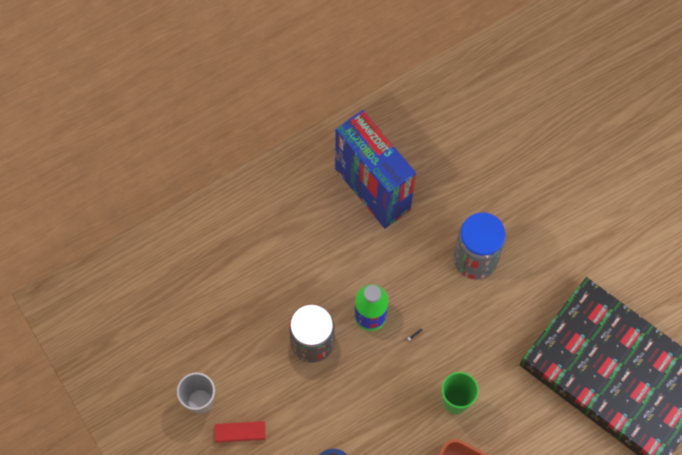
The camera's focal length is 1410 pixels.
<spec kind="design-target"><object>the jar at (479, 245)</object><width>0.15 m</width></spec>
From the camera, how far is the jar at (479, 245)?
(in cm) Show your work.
True span ~ 8.3 cm
Edge pixels: (458, 238), (501, 253)
Apparent span = sqrt((501 - 458)**2 + (253 - 238)**2) = 46 px
Distance = focal length * true span / apparent span = 1410 * 8.3 / 46 = 254.4 cm
